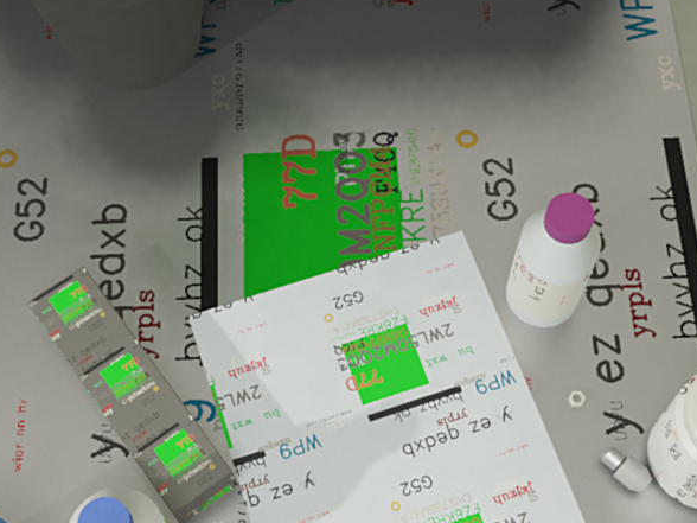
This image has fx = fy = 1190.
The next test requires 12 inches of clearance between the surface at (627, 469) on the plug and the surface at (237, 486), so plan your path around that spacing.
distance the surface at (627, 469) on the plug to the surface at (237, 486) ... 10 inches
